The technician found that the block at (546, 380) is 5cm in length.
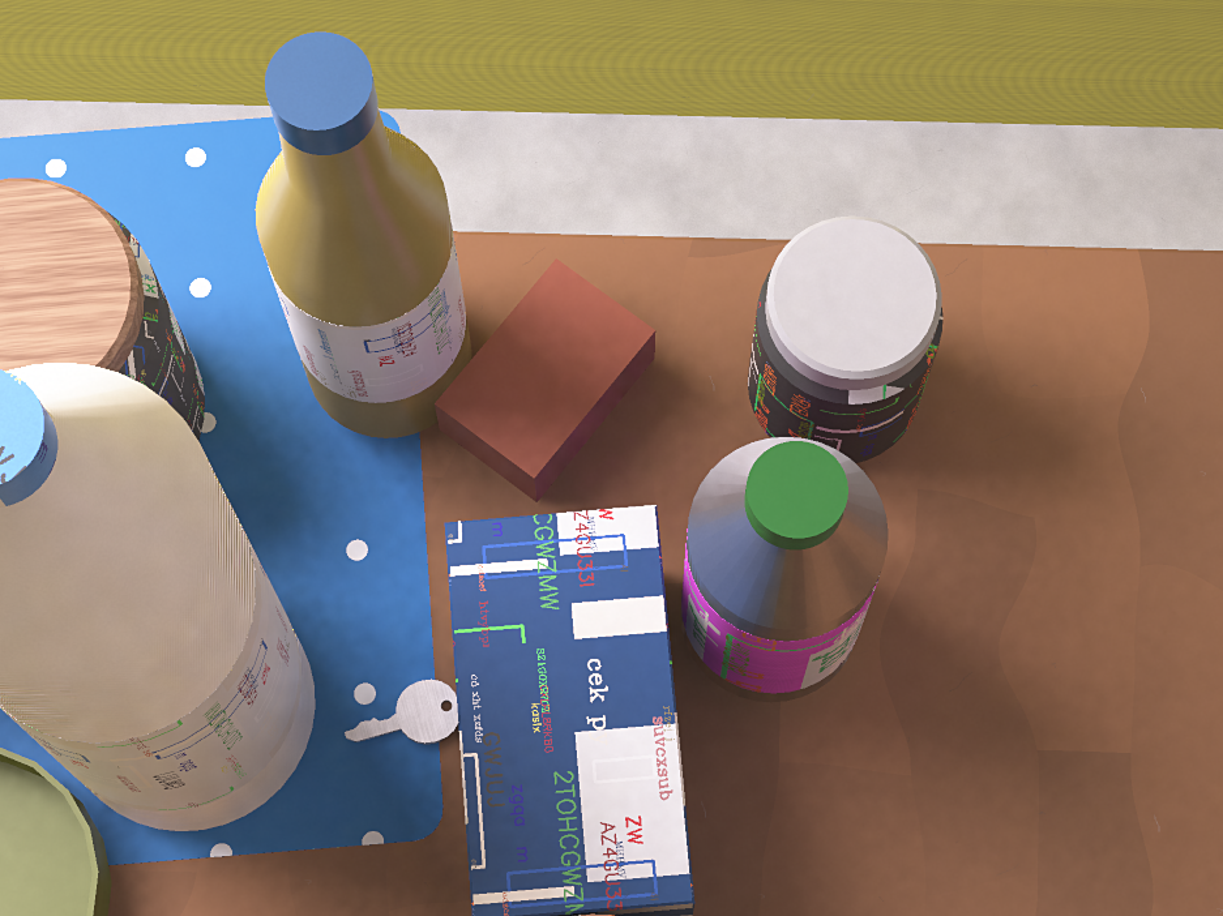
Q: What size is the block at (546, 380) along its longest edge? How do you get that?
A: True span = 5.0 cm, as given
So the length is 5.0 cm.
